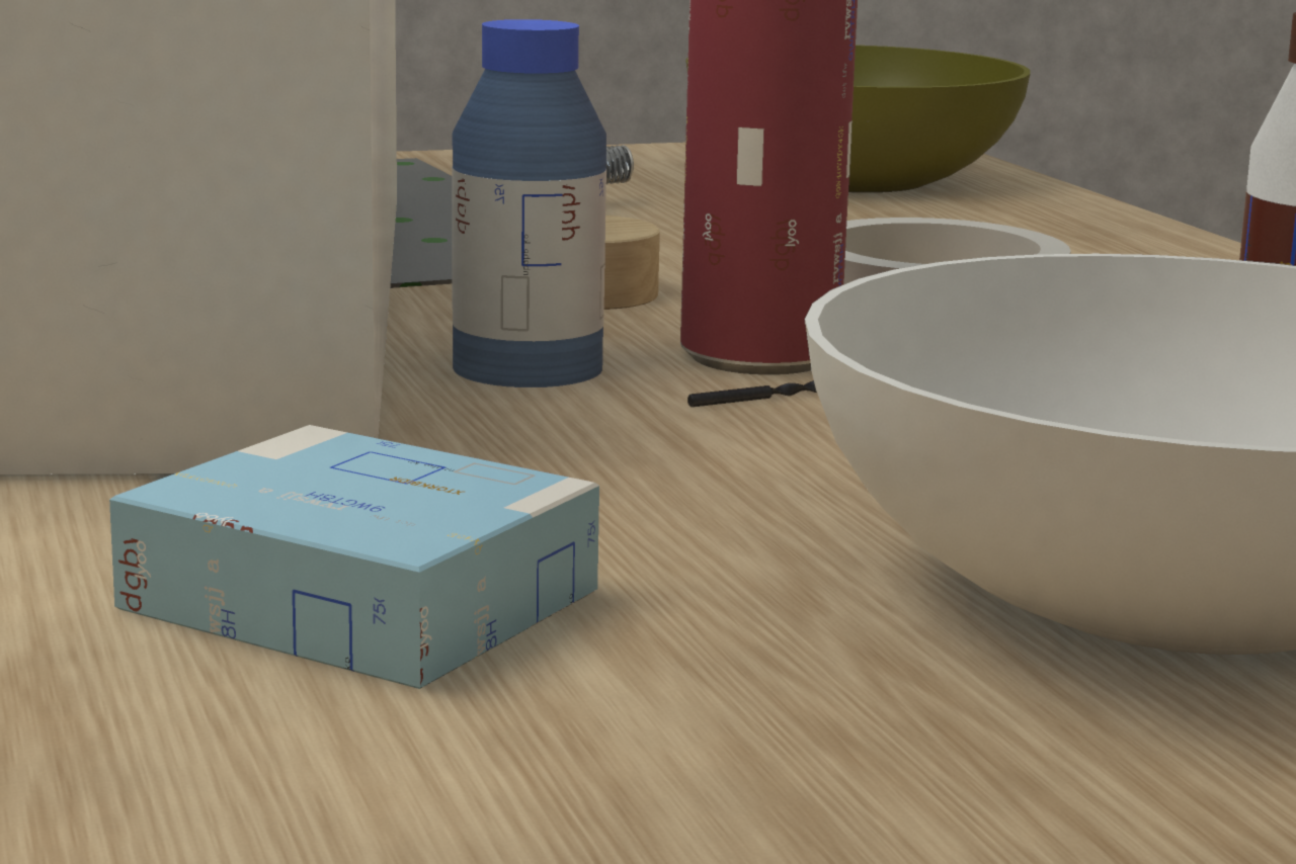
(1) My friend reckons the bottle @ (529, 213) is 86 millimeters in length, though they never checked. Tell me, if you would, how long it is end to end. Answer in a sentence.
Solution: Along its longest axis, the bottle @ (529, 213) measures 113 millimeters.
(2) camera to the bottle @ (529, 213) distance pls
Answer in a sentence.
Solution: The bottle @ (529, 213) is at a depth of 682 millimeters.
